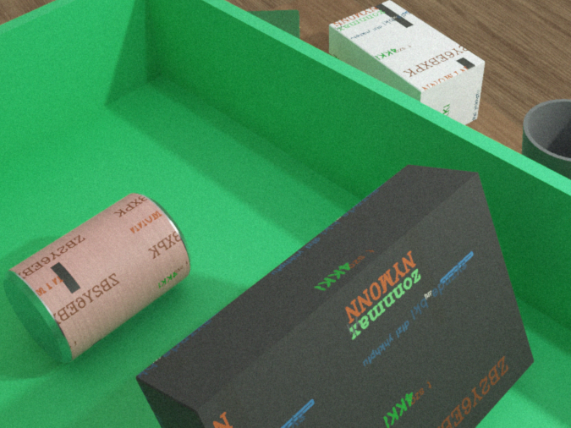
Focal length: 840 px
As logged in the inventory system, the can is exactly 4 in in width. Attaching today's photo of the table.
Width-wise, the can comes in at 4 in.
